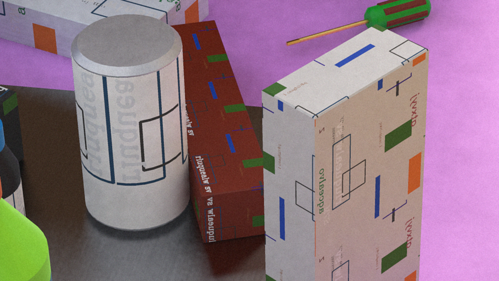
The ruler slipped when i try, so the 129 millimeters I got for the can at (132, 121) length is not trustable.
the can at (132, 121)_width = 65 millimeters
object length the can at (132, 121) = 134 millimeters
